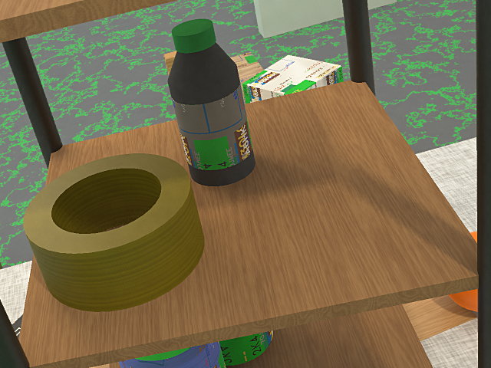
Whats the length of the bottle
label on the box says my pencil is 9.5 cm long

12.6 cm

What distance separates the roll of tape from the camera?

44.7 cm

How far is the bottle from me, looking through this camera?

52.9 cm

